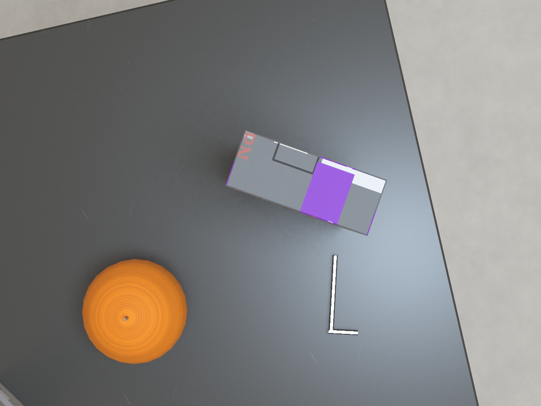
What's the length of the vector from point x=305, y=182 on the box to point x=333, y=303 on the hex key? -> 189 mm
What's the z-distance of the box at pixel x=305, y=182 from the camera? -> 506 mm
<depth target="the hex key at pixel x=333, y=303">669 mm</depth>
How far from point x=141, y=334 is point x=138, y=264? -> 53 mm
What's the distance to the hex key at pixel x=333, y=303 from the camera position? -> 669 mm
